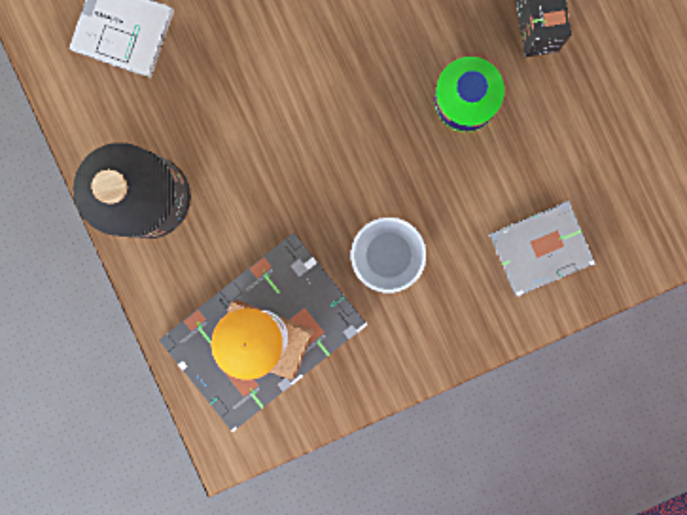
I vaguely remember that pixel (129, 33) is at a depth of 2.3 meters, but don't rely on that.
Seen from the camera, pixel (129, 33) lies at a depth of 2.18 meters.
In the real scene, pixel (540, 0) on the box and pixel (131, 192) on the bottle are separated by 0.44 meters, point to point.
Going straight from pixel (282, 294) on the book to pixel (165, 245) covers 0.14 meters.
